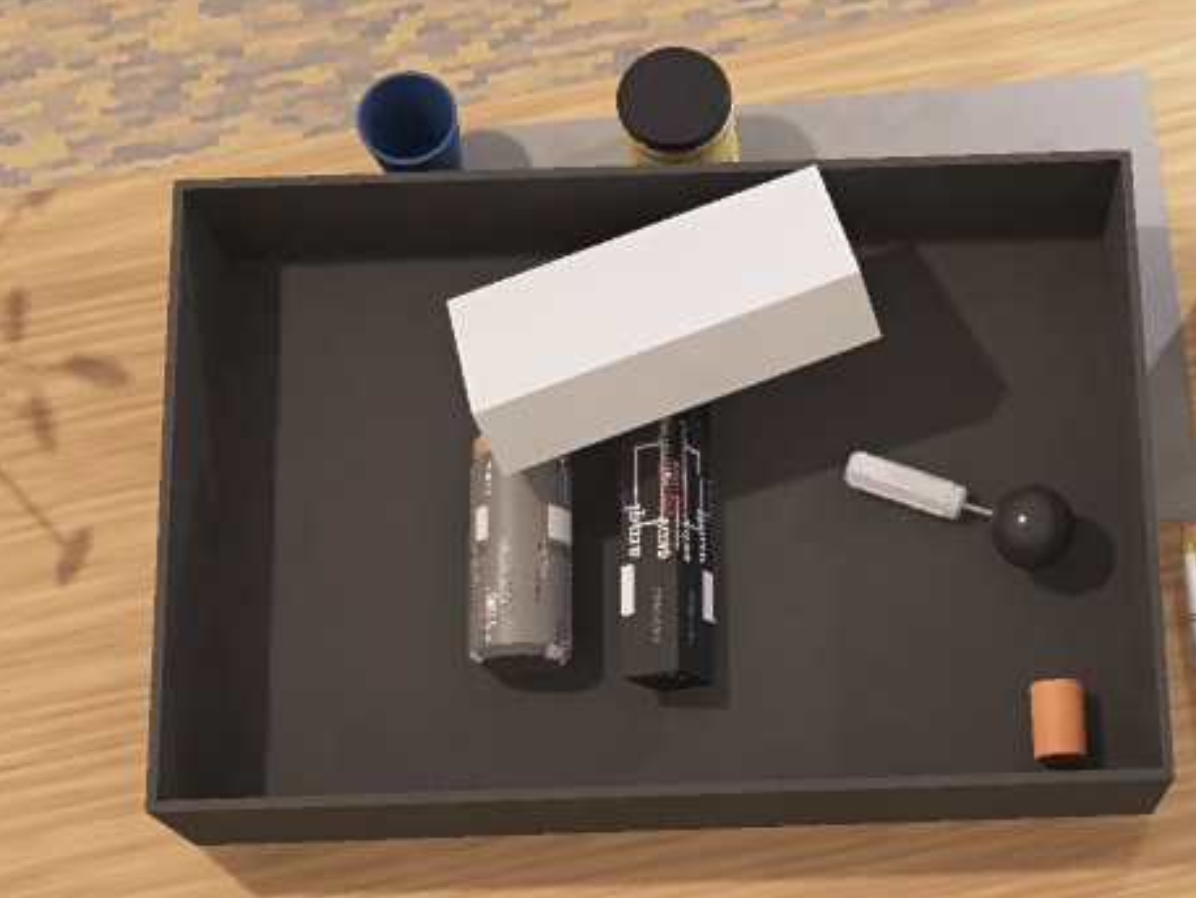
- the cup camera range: 1.72 m
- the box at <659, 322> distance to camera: 1.55 m
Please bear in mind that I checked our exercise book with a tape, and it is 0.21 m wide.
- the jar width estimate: 0.06 m
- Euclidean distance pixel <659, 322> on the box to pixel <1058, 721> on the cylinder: 0.35 m
